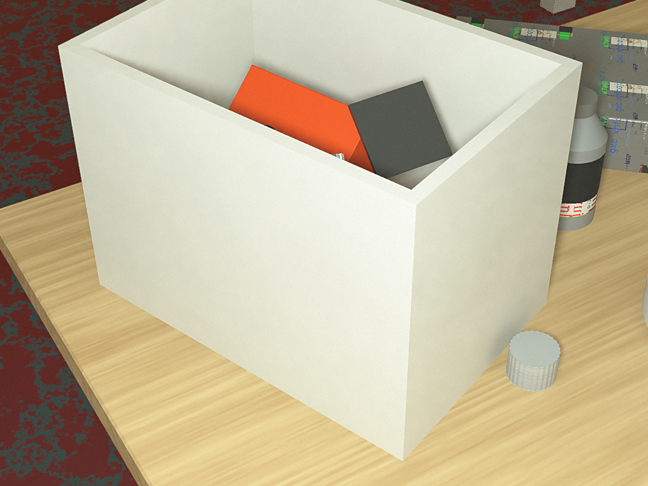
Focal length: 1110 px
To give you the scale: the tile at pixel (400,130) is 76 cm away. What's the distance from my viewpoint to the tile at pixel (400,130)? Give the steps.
Distance ≈ 76.0 cm, as given
There's nothing to calculate: the depth is 76.0 cm.
